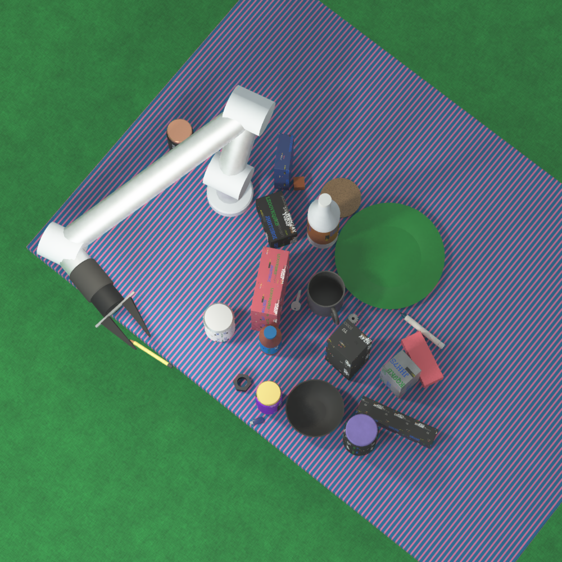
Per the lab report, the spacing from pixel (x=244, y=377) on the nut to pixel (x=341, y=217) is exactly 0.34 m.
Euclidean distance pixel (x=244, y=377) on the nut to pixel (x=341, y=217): 0.34 m
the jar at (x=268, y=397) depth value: 3.52 m
